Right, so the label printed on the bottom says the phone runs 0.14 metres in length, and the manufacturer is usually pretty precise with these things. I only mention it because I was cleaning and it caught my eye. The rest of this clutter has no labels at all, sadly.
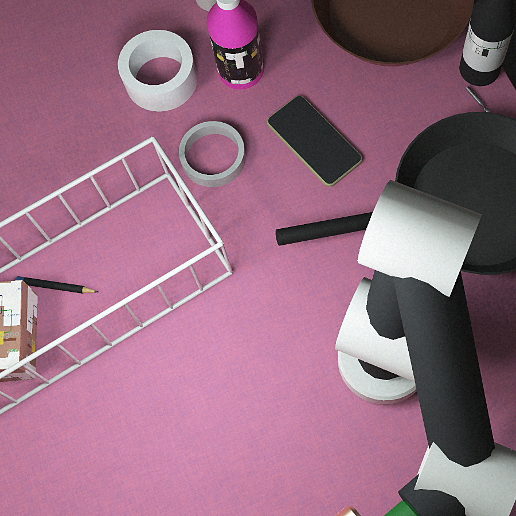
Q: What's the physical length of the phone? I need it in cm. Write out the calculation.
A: Physical size ≈ 14.0 cm (given)
So the length is 14.0 cm.
